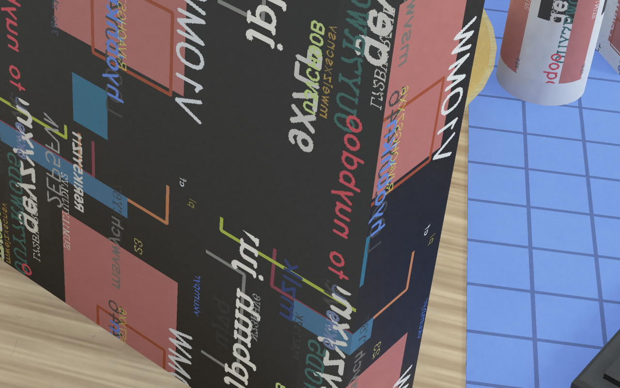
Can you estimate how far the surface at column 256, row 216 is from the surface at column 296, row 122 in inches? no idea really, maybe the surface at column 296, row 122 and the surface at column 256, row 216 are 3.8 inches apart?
2 inches
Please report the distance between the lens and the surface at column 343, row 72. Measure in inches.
17 inches
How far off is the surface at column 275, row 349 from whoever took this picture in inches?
20.6 inches
